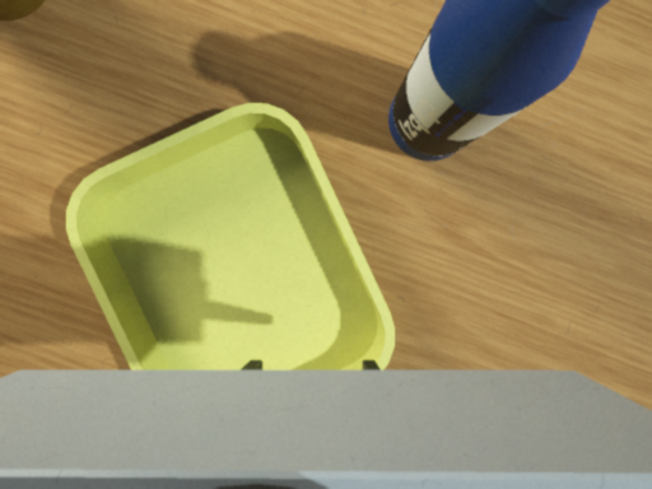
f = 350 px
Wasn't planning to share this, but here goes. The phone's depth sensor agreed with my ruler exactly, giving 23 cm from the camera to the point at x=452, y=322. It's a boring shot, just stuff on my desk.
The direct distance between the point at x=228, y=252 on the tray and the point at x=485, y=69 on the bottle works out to 17 cm.
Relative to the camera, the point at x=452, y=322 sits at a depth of 23 cm.
